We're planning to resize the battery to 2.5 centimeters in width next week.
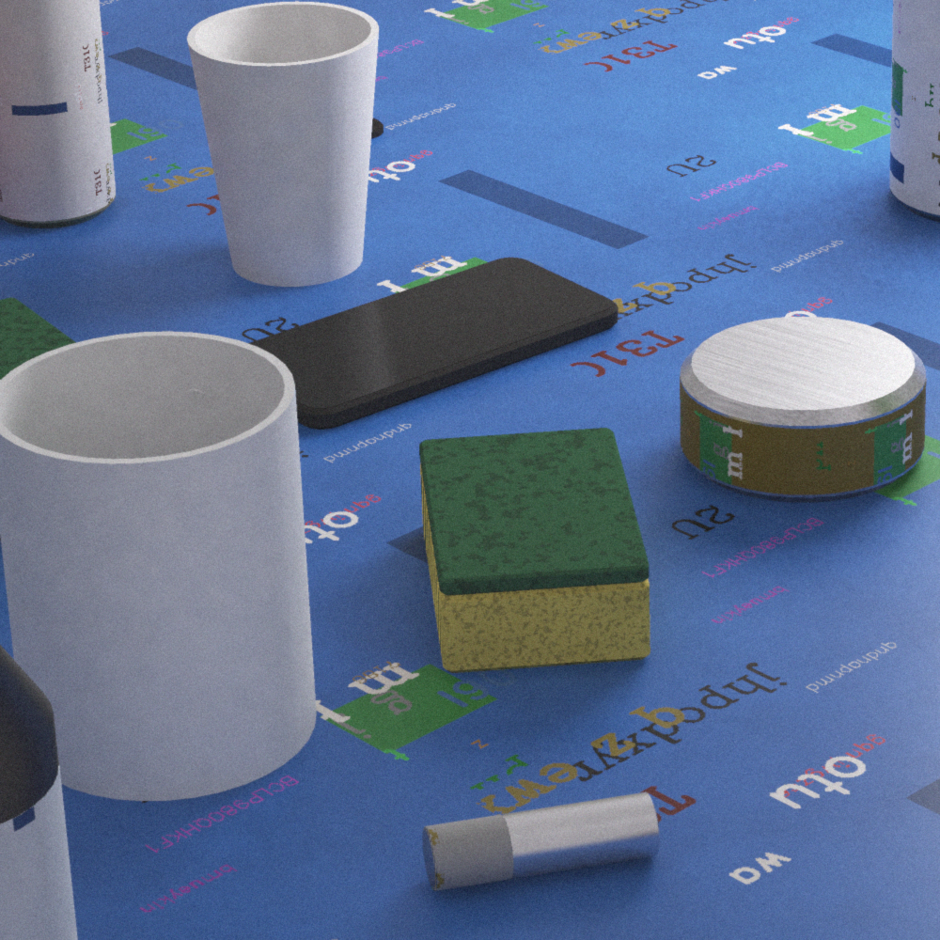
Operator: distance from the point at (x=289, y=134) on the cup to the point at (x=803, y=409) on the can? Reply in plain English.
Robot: The straight-line distance between the point at (x=289, y=134) on the cup and the point at (x=803, y=409) on the can is 26.5 centimeters.
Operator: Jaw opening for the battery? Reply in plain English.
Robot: The span of the battery from edge to edge is 1.8 centimeters.
